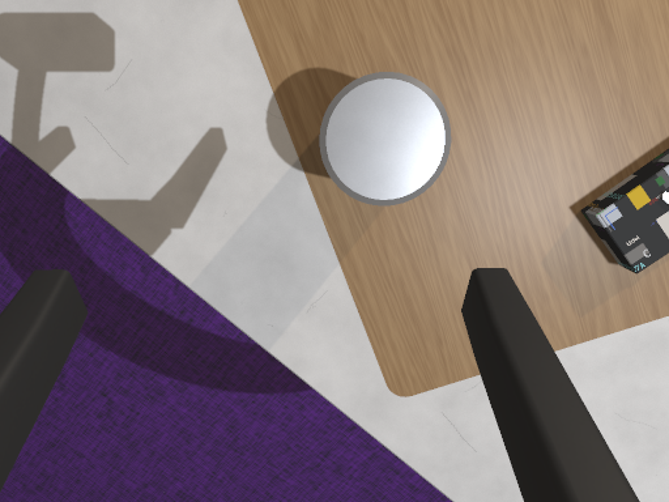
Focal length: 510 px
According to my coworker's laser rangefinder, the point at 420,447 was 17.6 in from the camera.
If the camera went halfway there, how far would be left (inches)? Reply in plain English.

It works out to 8.8 in.

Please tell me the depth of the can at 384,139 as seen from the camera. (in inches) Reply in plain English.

That's 11.2 in.

